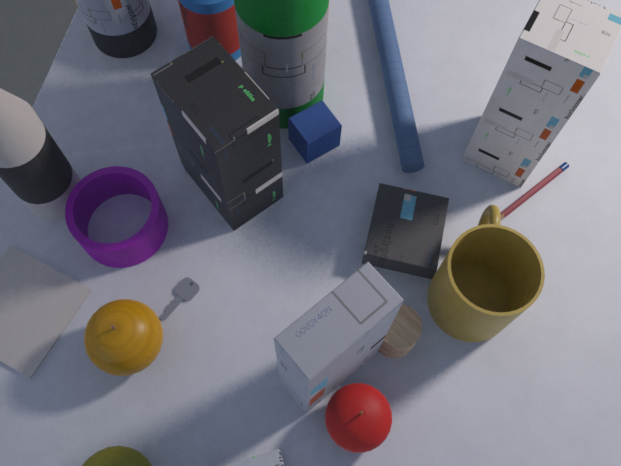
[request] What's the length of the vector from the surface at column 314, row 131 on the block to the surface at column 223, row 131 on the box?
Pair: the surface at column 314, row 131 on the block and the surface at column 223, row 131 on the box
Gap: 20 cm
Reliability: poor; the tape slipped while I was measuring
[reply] Roughly 16.6 cm
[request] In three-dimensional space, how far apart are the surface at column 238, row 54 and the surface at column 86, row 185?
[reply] Roughly 24.1 cm
